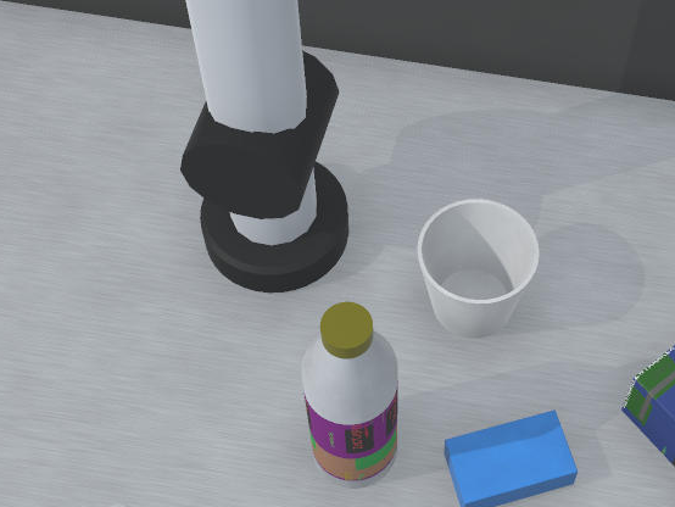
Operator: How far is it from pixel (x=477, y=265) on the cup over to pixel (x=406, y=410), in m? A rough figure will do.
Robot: 0.13m
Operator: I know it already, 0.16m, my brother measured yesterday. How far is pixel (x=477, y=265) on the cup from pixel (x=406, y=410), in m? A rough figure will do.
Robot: 0.16m
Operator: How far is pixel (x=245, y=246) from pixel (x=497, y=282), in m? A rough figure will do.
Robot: 0.24m
